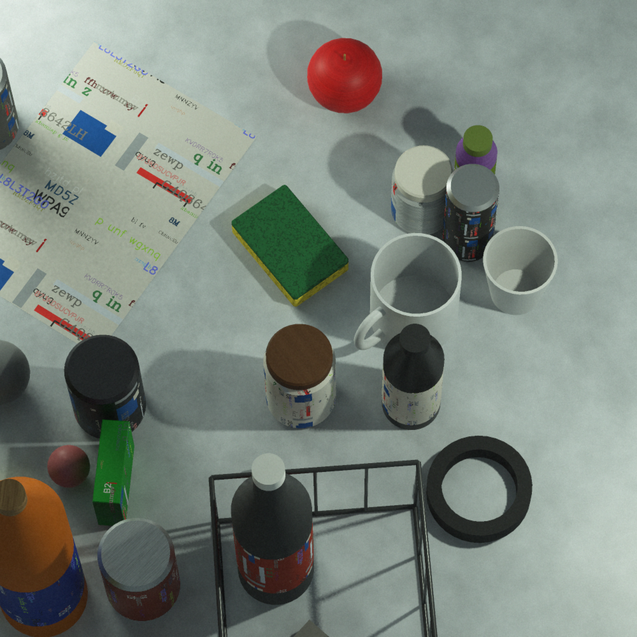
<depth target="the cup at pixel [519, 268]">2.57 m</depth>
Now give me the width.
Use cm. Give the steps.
Distance from the camera ~ 257.0 cm, as given
Endpoints: (487, 277), (557, 261)
Span in pixels = sqrt((557 - 487)**2 + (277 - 261)**2) = 72 px
Focal length ~ 2790 px
Real span = distance from the camera * span in pixels / focal length = 257.0 * 72 / 2790 = 6.6 cm
